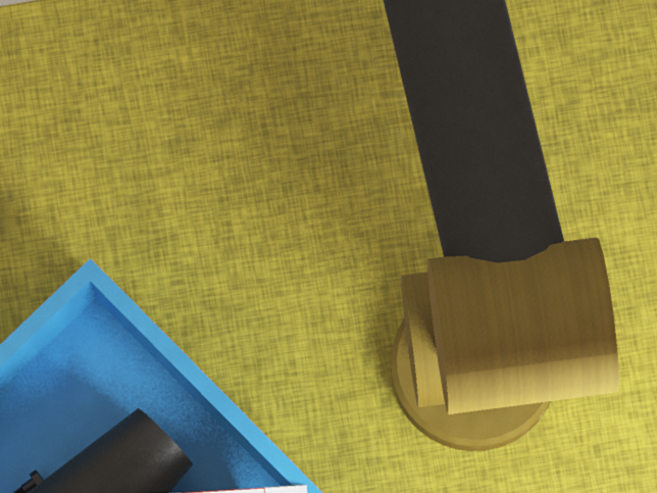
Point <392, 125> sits 3.09 metres from the camera.
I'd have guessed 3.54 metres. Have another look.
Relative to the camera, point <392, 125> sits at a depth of 3.09 metres.
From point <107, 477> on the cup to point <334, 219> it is 0.26 metres.
